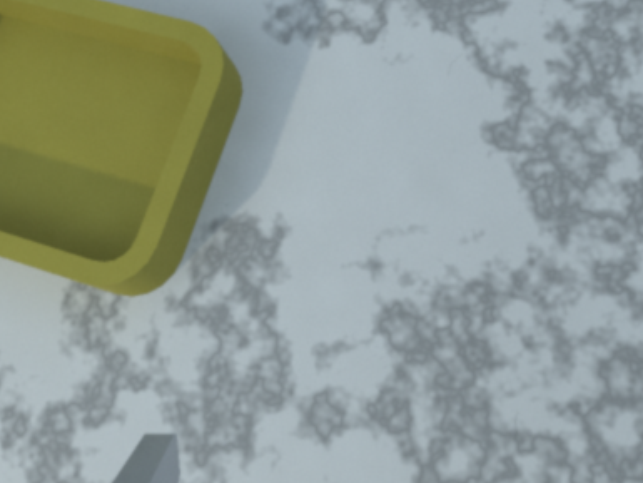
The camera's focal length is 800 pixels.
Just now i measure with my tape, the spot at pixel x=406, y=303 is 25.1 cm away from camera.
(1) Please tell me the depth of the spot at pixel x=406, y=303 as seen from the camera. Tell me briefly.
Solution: The distance from the camera to the spot at pixel x=406, y=303 is 25.1 cm.
